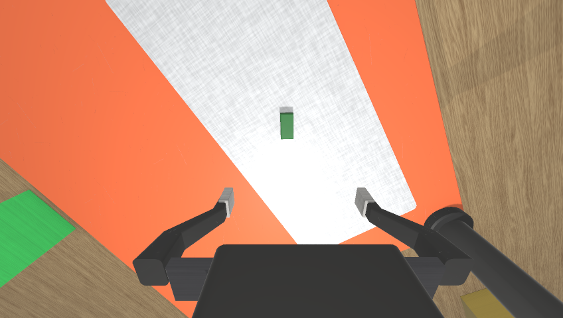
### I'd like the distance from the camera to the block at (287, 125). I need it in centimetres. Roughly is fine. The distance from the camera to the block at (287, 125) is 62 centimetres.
62 centimetres.

